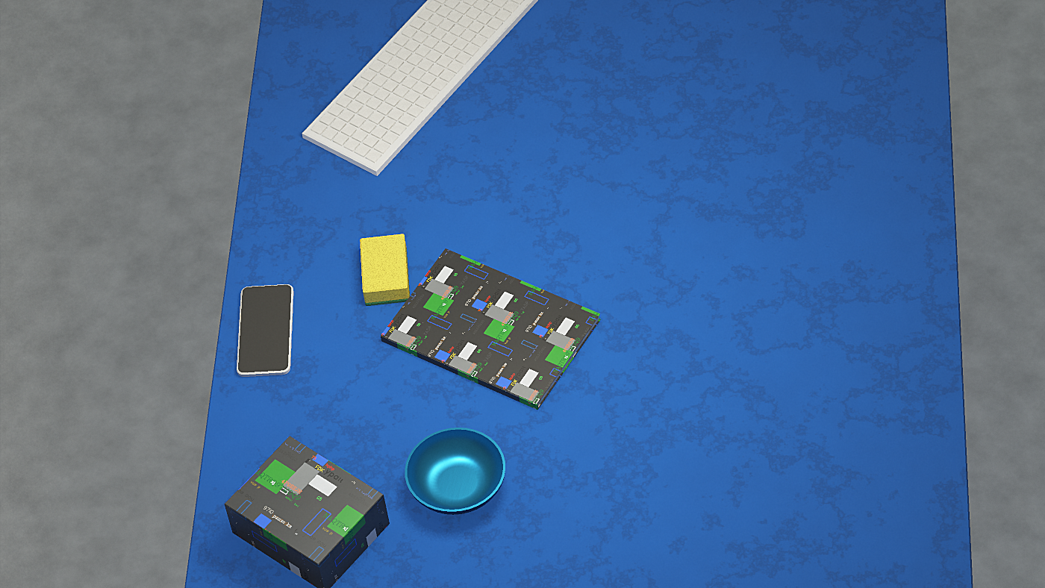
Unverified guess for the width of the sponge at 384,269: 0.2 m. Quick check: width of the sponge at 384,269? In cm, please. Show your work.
Distance: about 409.1 cm
Opposite edges: (361, 271), (407, 268)
Span in the image = sqrt((407 - 361)^2 + (271 - 268)^2) = 46 px
Focal length: about 3090 px
True span = distance * span in the image / focal length = 409.1 * 46 / 3090 = 6.1 cm
